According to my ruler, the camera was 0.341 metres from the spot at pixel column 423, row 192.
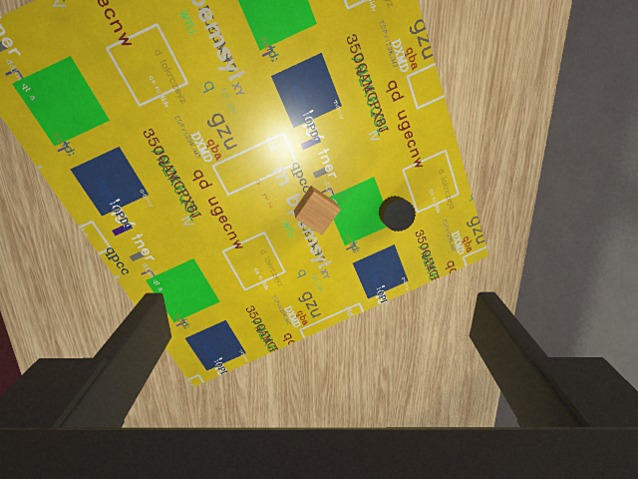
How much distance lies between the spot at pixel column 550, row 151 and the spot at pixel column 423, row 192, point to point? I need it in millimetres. 457
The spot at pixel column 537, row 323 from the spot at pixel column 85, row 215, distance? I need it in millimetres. 762
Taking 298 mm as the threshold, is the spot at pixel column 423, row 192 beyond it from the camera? yes
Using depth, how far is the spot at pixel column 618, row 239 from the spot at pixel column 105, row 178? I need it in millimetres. 657
